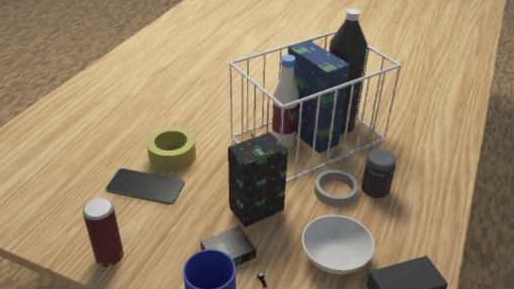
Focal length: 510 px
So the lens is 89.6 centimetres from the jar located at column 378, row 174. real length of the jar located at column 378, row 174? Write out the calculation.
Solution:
Distance = 89.6 cm (given)
Edges: (374, 197), (383, 150)
Size in pixels = √((383 - 374)² + (197 - 150)²) = 48 px
True size = distance · size in pixels / focal length = 89.6 · 48 / 510 = 8.4 cm
